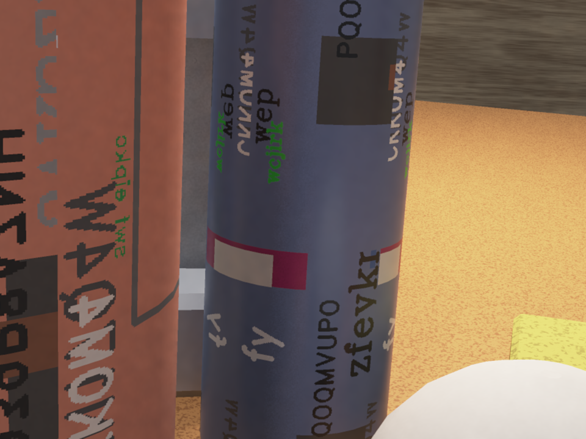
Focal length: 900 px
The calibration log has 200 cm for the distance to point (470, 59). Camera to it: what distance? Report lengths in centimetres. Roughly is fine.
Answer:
200 cm
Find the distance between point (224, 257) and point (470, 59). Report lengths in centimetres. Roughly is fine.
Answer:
around 190 cm
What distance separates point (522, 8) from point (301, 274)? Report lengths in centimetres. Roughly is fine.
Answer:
around 194 cm
